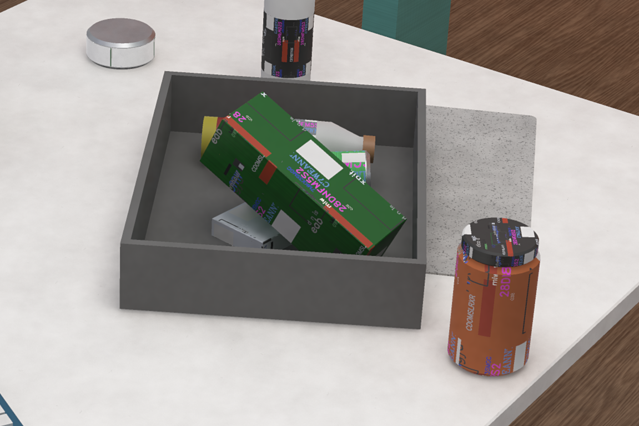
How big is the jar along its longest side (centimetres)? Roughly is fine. 15 centimetres
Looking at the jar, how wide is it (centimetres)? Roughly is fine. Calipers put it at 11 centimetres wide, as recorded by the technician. 11 centimetres
